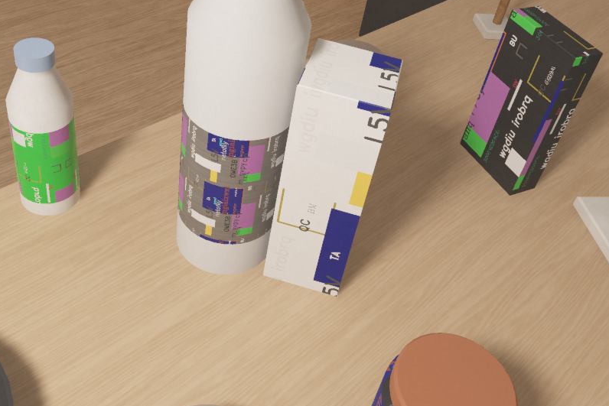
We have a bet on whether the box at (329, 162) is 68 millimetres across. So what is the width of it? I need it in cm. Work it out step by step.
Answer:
Depth ≈ 50.9 cm
Endpoints: (284, 153), (370, 178)
Size in pixels = √((370 - 284)² + (178 - 153)²) = 90 px
Focal length ≈ 680 px
Physical size = depth · size in pixels / focal length = 50.9 · 90 / 680 = 6.7 cm
